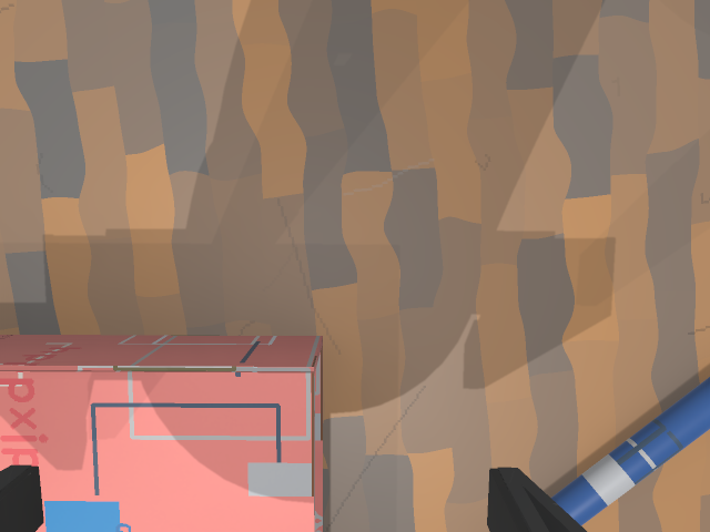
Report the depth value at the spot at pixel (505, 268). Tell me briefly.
5 inches or so.
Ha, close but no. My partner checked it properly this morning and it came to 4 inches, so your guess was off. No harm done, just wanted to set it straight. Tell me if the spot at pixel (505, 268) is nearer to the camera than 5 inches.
Yep.
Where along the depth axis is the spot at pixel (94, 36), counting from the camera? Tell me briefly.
It's 4 inches away.
